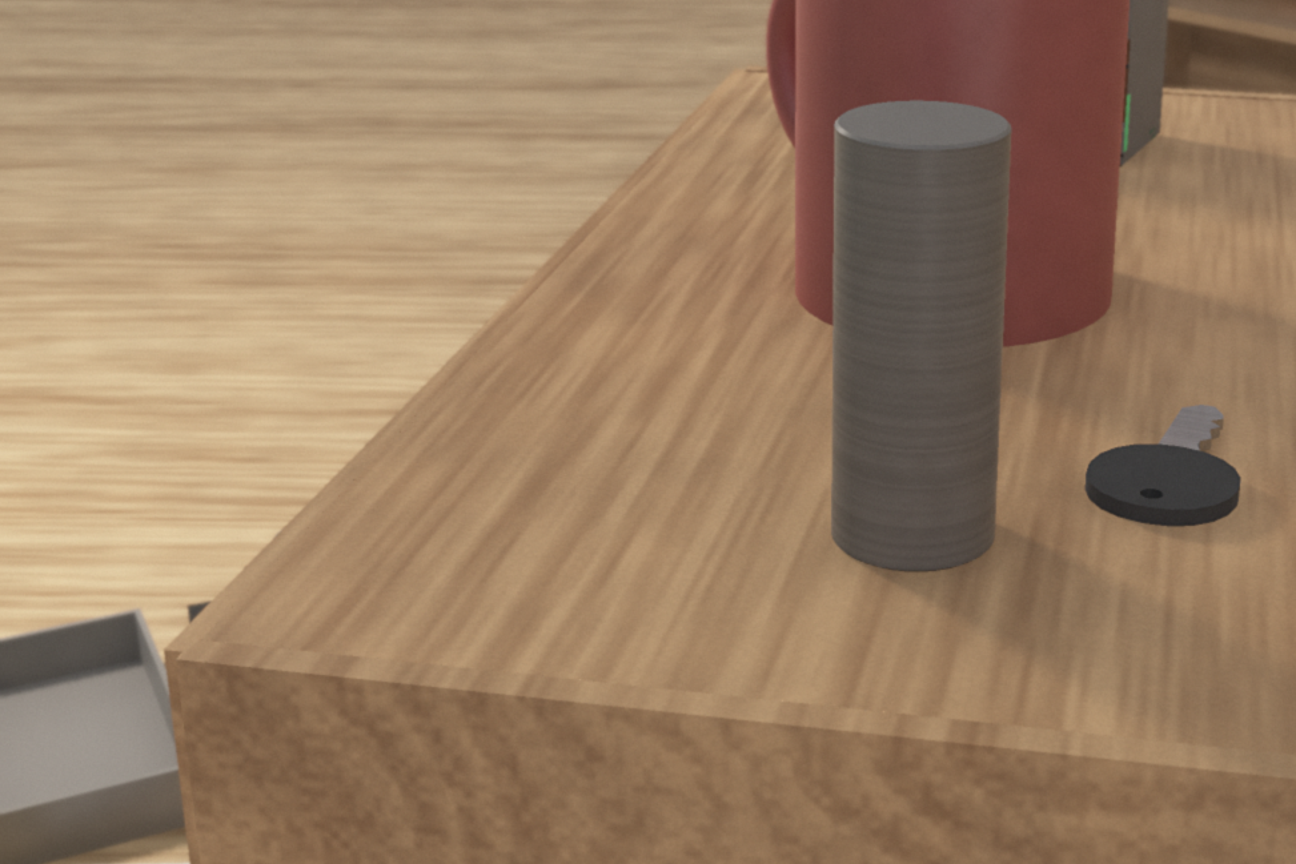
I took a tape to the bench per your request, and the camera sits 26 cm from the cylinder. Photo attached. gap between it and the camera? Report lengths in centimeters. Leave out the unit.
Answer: 26
